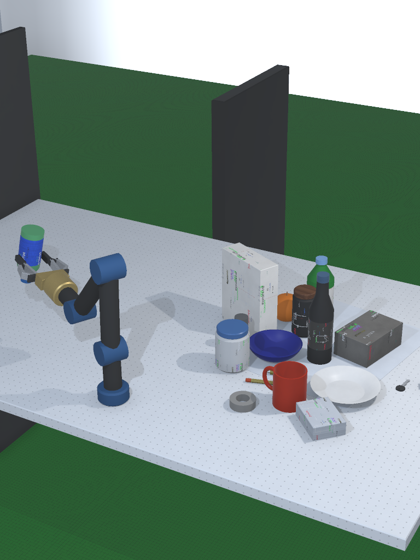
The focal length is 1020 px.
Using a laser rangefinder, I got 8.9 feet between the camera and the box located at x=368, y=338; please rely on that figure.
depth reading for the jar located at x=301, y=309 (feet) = 9.2
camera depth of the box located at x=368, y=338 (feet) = 8.9
